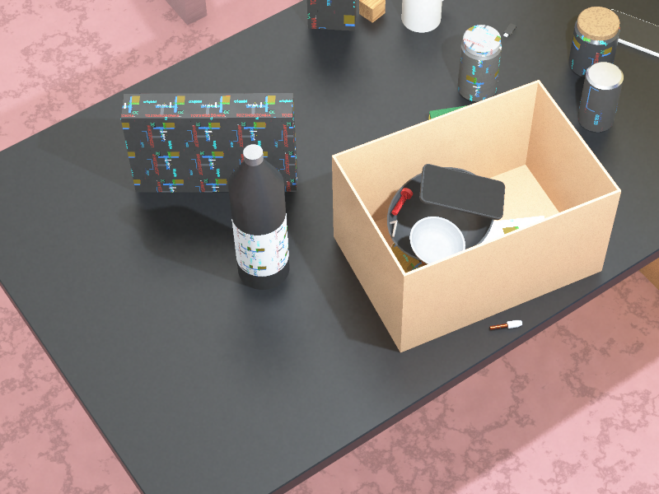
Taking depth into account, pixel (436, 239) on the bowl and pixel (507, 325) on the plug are 0.2 m apart.
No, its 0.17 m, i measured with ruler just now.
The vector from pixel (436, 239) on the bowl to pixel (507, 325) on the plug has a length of 0.17 m.
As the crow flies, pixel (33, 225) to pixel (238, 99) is 0.38 m.
